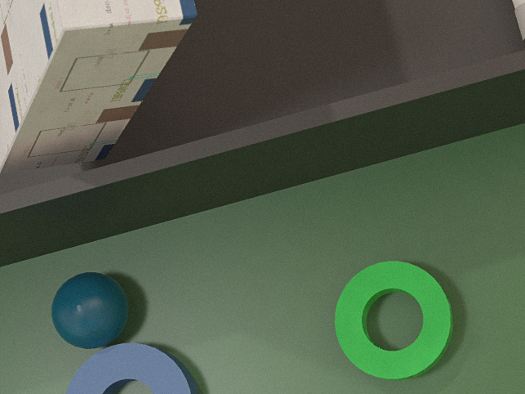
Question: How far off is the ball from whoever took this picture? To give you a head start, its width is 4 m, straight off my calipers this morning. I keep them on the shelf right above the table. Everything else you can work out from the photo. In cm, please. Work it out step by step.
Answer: 4 m can't be right, so I'll go by the picture.
Real size ≈ 3.9 cm
Edges: (51, 310), (127, 310)
Apparent size = 127 - 51 = 76 px
Focal length ≈ 1530 px
Depth = focal length · real size / apparent size = 1530 · 3.9 / 76 = 78.5 cm
